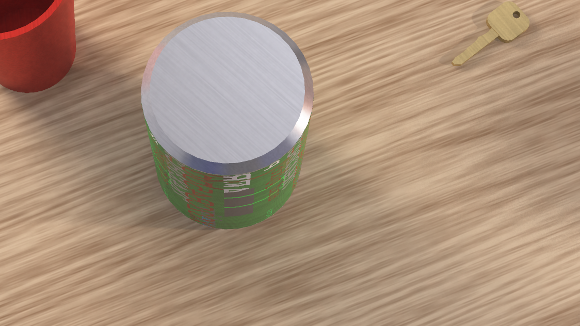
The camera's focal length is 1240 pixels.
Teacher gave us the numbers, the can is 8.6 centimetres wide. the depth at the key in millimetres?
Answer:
778 millimeters
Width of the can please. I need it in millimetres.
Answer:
86 millimeters
